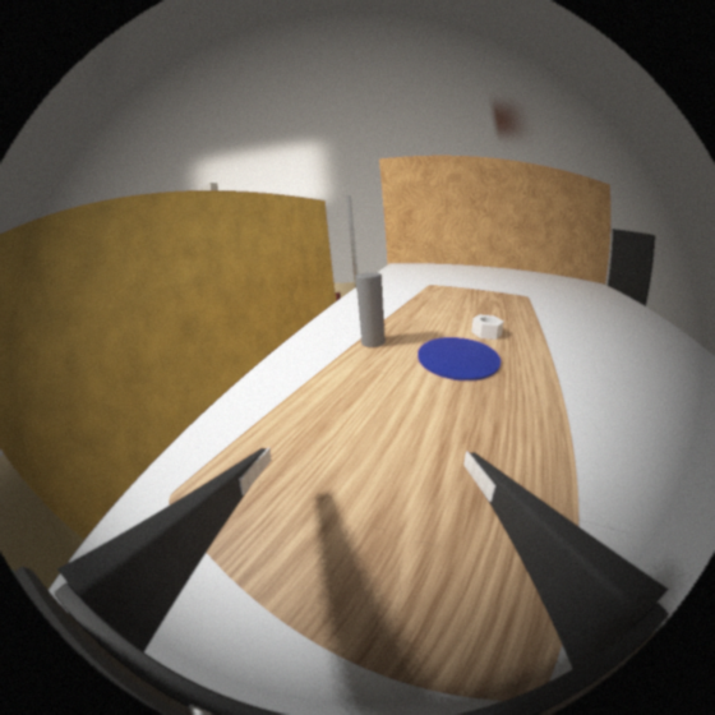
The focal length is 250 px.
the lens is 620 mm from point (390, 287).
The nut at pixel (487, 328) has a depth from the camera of 312 mm.
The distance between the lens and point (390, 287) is 620 mm.
